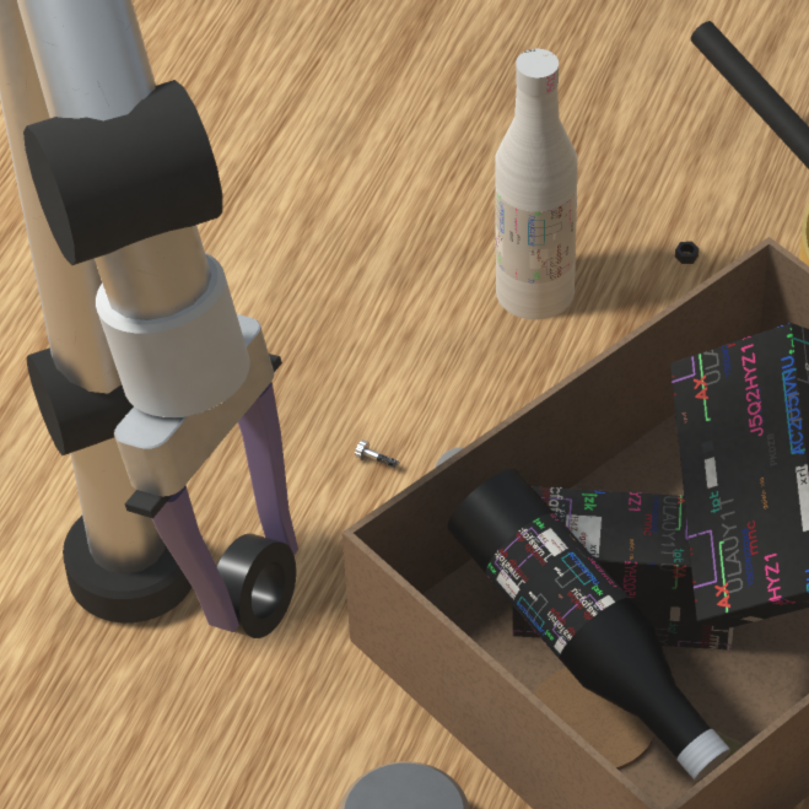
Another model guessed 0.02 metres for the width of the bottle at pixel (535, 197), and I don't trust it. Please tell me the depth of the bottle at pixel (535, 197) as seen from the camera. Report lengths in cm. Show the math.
Real span ≈ 5.9 cm
Endpoints: (495, 184), (576, 184)
Apparent span = 576 − 495 = 81 px
Focal length ≈ 2750 px
Distance from the camera = focal length × real span ÷ apparent span = 2750 × 5.9 ÷ 81 = 200.3 cm
